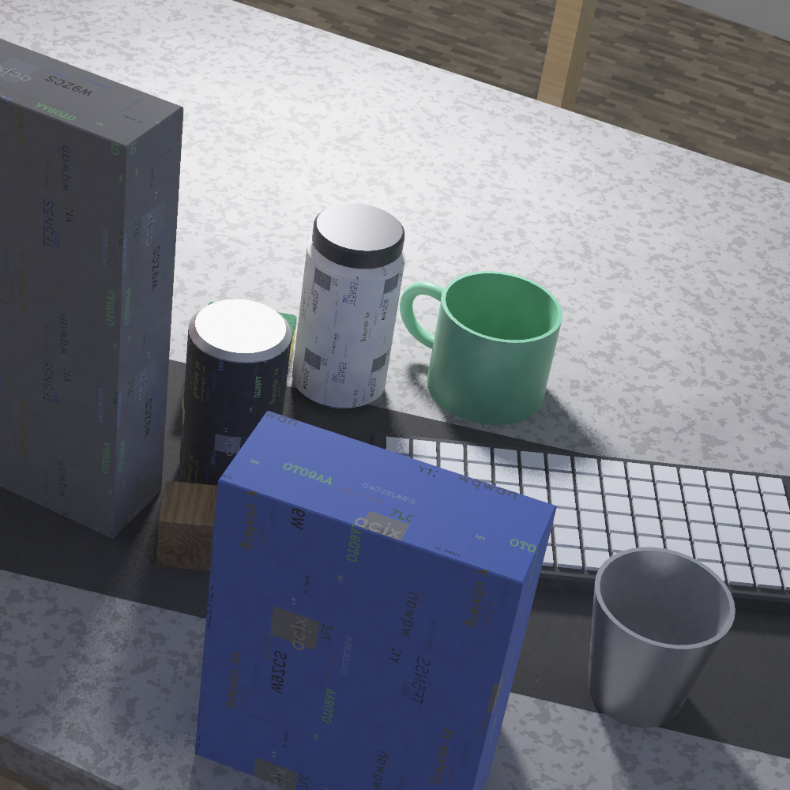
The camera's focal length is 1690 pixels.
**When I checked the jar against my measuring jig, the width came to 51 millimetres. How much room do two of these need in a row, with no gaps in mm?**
102

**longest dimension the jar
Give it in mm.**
112

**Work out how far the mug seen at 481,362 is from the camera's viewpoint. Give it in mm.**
908

